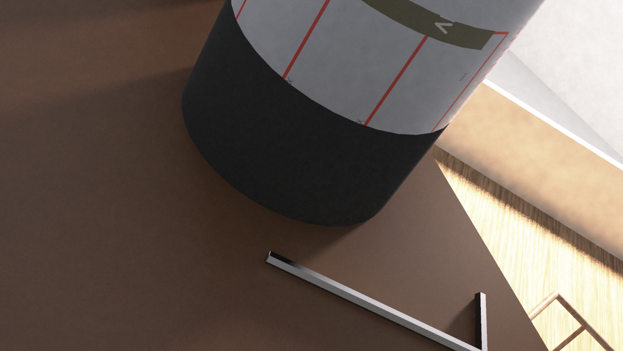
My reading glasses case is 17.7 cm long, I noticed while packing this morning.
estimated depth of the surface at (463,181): 147.4 cm
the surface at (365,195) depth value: 23 cm
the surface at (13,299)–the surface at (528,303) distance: 122.8 cm
